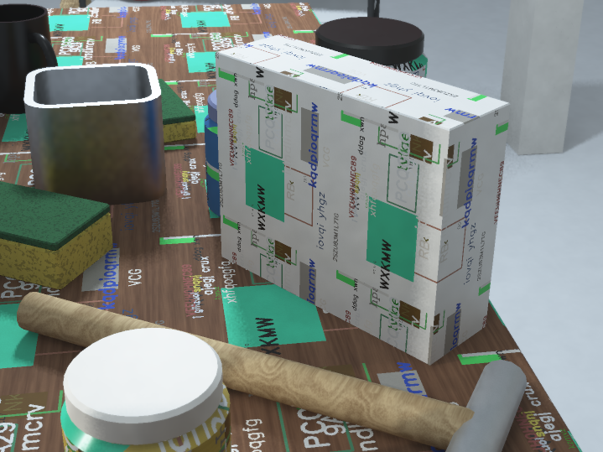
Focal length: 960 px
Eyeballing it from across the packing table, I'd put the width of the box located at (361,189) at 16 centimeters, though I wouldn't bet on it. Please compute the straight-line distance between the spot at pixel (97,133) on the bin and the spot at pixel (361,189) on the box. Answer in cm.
26.7
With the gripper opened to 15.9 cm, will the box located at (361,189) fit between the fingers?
no
